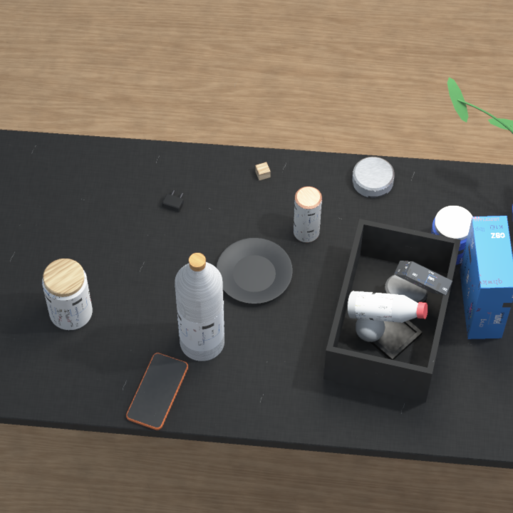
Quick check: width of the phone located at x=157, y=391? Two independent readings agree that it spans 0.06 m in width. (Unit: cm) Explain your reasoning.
Actual span = 6.0 cm (from the question)
Answer: 6.0 cm
